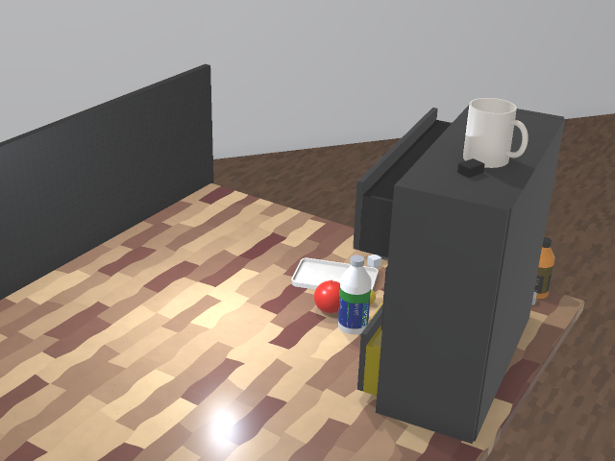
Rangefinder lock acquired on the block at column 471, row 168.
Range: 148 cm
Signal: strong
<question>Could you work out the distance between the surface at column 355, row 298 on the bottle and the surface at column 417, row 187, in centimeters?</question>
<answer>49</answer>
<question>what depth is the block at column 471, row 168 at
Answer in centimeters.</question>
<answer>148</answer>
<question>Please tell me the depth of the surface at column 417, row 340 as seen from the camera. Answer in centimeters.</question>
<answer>157</answer>
